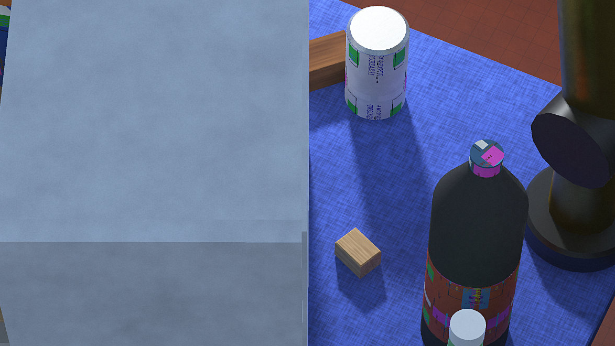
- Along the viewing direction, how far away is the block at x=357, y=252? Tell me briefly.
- I'd estimate 203 cm.
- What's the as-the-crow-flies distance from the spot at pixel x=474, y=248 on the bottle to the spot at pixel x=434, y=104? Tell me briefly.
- Straight line: 39 cm.
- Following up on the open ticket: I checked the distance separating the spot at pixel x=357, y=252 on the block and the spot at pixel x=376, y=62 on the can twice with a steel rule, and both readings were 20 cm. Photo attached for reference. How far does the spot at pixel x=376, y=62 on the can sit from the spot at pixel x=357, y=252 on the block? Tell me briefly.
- 20 cm
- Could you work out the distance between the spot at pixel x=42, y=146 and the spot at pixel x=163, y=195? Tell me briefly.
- I get 9 cm.
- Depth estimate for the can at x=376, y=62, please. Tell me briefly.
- 207 cm.
